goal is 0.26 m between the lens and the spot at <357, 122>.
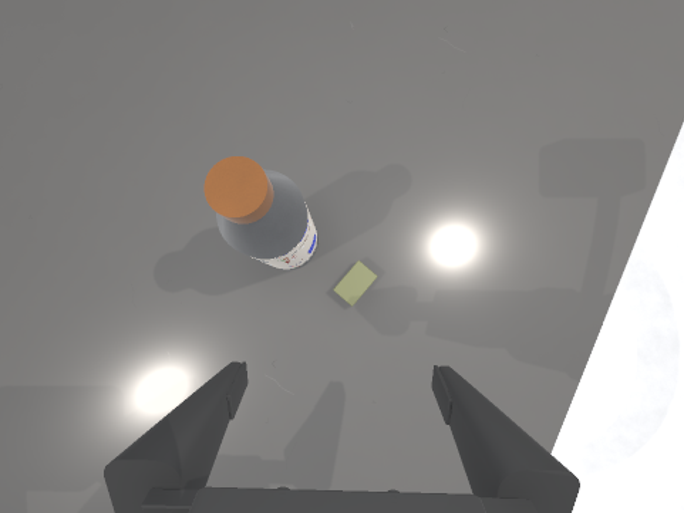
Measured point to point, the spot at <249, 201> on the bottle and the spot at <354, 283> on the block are 0.15 m apart.
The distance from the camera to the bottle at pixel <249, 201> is 0.14 m.
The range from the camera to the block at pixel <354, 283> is 0.27 m.
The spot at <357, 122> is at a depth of 0.31 m.
